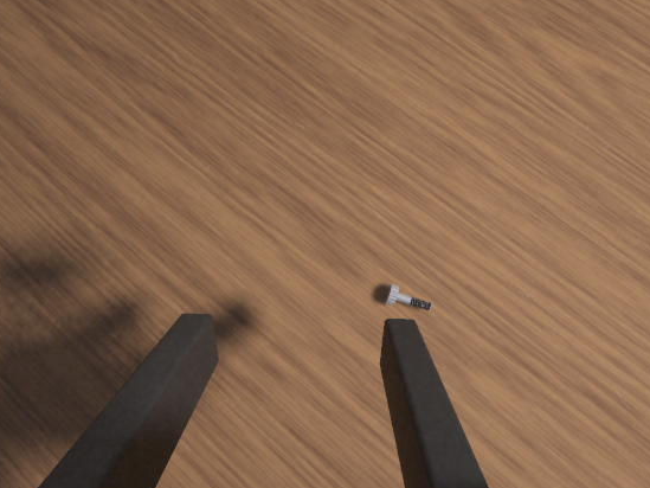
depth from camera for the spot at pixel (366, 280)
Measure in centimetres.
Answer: Roughly 22 centimeters from the viewpoint.
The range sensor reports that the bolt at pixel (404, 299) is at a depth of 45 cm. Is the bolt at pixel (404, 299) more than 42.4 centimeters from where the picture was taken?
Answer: Yes
